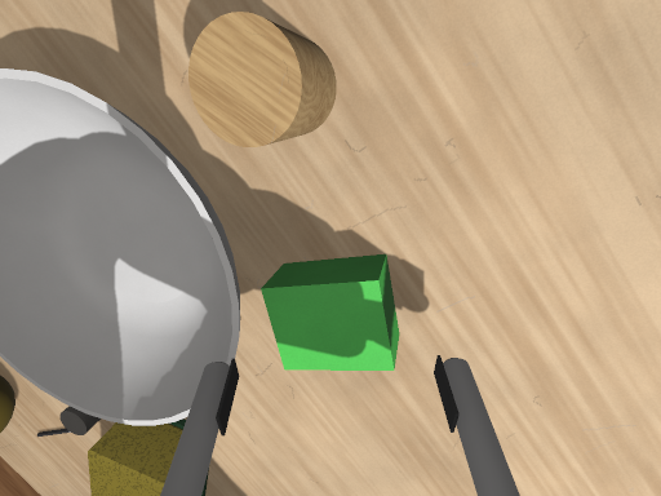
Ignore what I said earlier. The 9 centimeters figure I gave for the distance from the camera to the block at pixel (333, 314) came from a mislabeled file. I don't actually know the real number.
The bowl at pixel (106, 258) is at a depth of 19.4 centimeters.
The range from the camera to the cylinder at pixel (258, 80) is 10.3 centimeters.
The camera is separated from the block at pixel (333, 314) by 14.4 centimeters.
